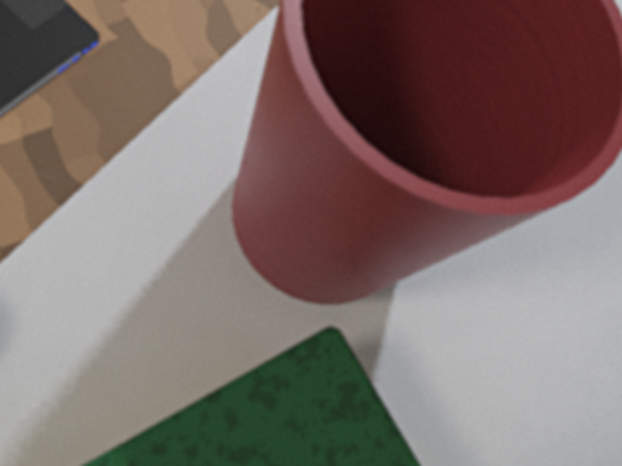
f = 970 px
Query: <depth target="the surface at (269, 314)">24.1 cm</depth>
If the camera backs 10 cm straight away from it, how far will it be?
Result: 34.1 cm
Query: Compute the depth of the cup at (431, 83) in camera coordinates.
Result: roughly 22.9 cm
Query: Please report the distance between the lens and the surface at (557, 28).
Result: roughly 19.4 cm
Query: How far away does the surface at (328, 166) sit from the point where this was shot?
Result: roughly 16.7 cm
